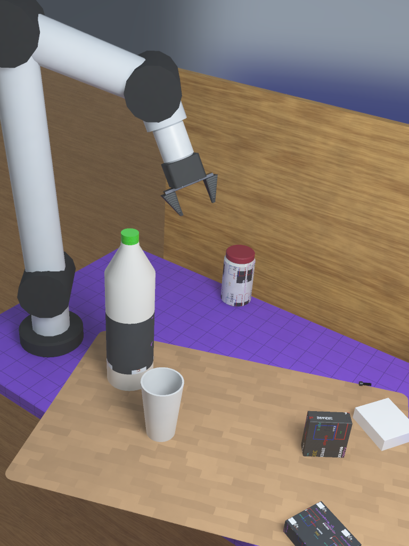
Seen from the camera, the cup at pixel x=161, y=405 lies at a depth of 103 centimeters.
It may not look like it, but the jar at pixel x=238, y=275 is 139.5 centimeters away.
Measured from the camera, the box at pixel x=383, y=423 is 111.9 centimeters away.
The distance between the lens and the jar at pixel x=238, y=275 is 139.5 centimeters.
